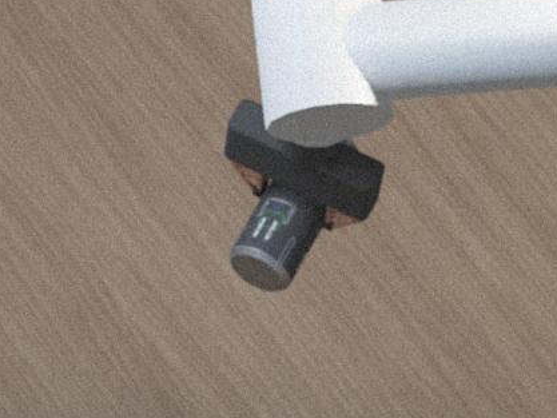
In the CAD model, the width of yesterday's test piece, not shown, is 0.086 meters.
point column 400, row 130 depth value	4.1 meters
